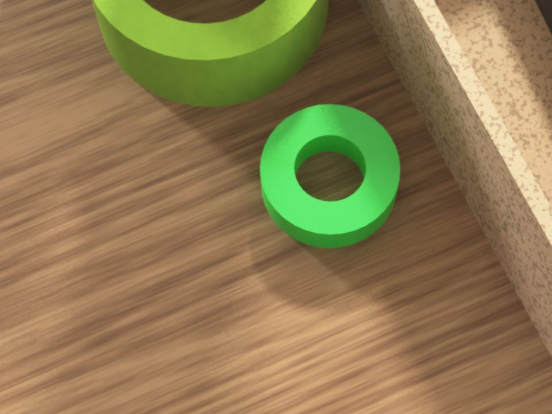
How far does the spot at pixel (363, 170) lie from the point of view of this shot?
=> 58.2cm
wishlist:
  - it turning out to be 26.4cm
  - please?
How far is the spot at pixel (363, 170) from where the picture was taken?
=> 58.2cm
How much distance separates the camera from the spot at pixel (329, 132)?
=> 57.4cm
